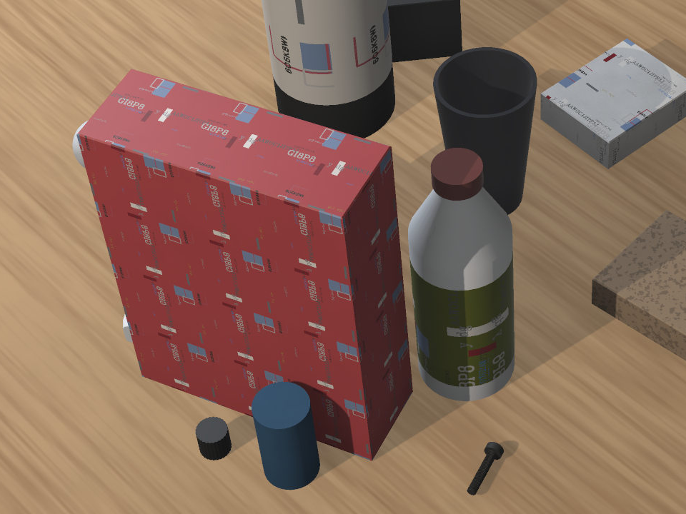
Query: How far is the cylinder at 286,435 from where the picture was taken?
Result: 1.054 meters.
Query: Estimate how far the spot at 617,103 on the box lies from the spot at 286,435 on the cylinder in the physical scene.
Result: 0.377 meters.
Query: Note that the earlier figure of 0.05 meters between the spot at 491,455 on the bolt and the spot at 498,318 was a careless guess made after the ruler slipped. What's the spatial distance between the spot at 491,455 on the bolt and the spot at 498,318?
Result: 0.086 meters.
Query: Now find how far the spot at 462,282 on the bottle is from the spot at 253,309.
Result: 0.124 meters.
